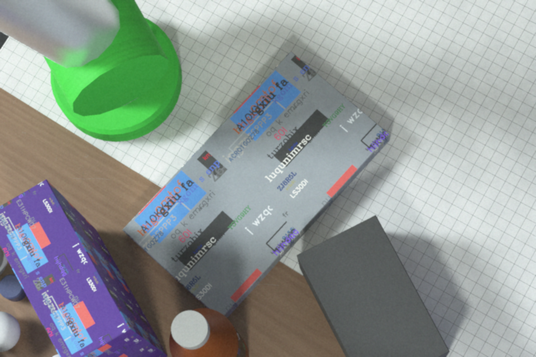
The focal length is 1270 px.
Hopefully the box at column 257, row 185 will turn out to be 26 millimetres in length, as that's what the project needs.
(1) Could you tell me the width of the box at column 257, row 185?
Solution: approximately 137 millimetres
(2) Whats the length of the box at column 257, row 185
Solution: approximately 250 millimetres
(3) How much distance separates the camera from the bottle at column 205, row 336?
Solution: approximately 1027 millimetres
